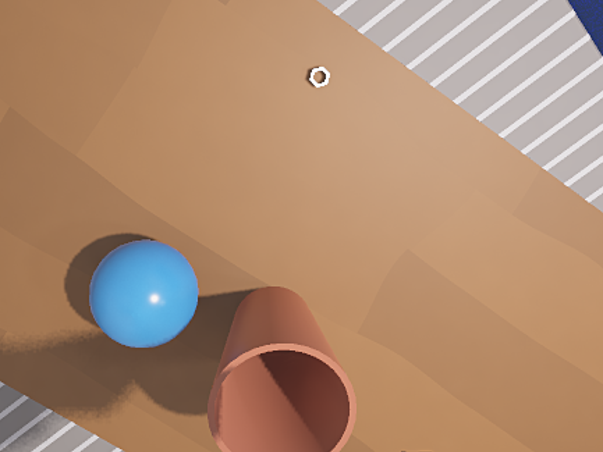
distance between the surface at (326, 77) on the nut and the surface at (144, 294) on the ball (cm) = 14.7
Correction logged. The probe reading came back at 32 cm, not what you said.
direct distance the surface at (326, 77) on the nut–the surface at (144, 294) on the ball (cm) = 32
